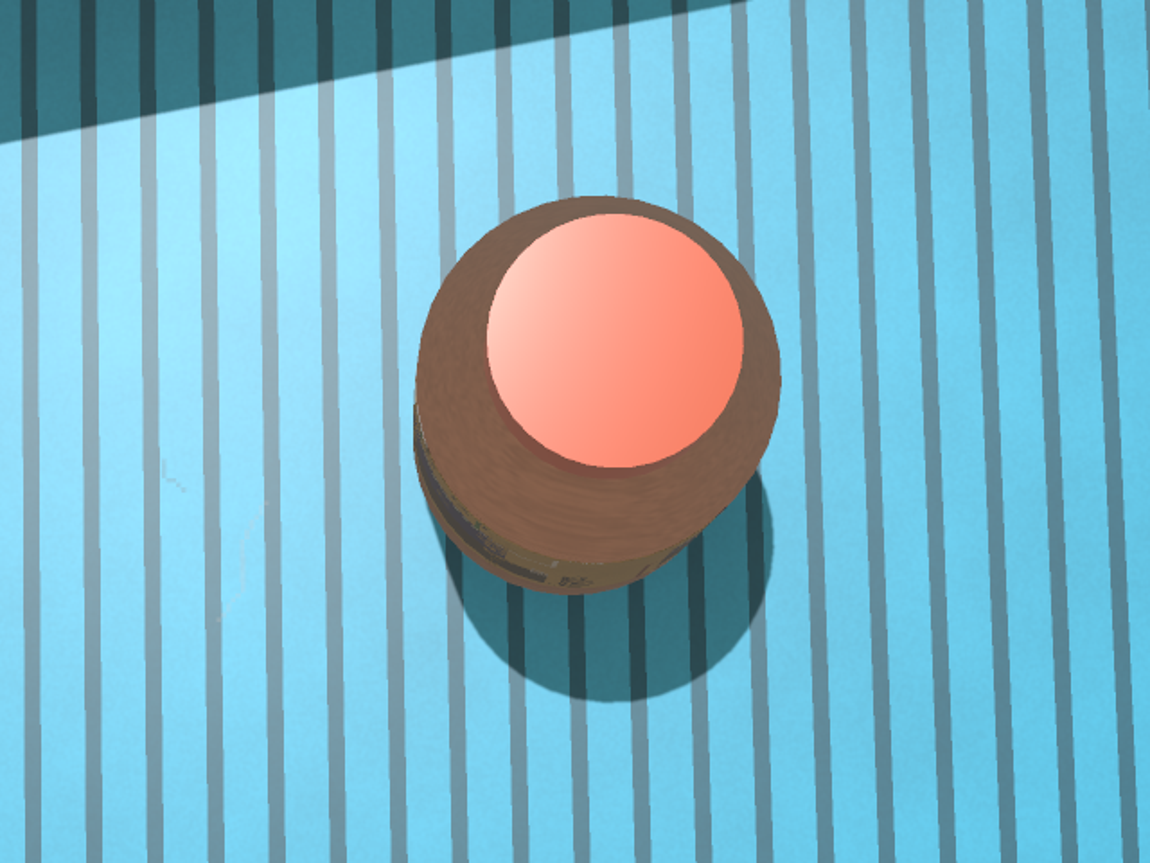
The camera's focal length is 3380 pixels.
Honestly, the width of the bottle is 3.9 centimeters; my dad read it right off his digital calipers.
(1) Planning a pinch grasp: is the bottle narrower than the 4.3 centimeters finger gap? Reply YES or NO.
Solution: YES
